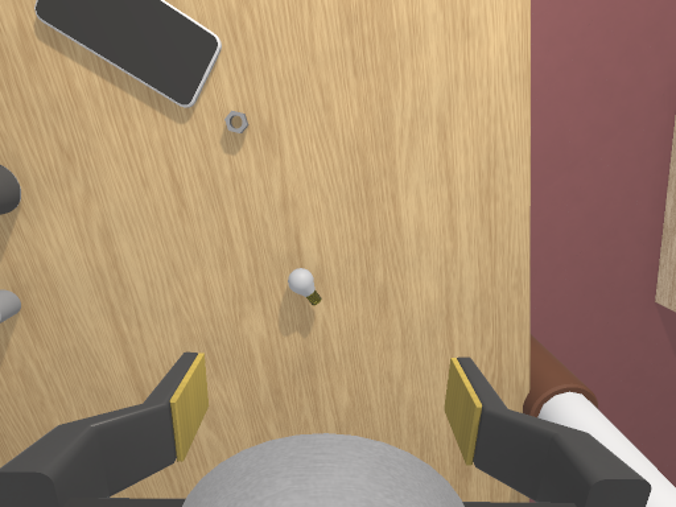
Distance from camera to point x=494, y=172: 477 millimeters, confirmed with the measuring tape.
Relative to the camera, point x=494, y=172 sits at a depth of 477 millimeters.
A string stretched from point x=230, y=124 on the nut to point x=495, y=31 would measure 314 millimeters.
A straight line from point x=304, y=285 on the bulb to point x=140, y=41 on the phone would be 318 millimeters long.
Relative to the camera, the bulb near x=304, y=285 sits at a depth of 474 millimeters.
